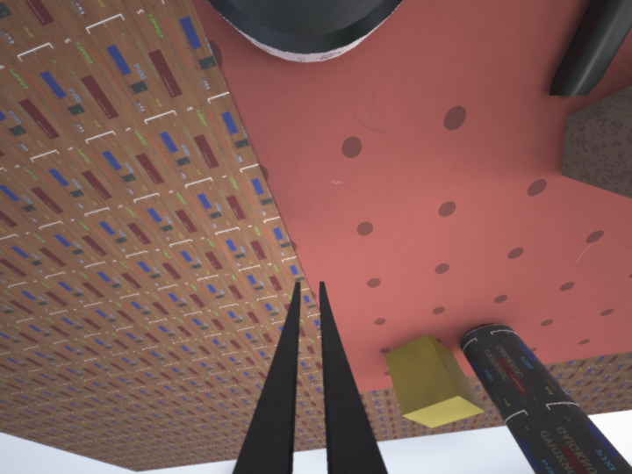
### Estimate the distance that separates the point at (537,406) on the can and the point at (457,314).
8 cm

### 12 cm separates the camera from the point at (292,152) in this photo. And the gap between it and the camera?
12 cm

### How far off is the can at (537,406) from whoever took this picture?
16 cm

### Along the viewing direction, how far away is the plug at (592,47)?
9 cm

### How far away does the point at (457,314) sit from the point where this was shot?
21 cm

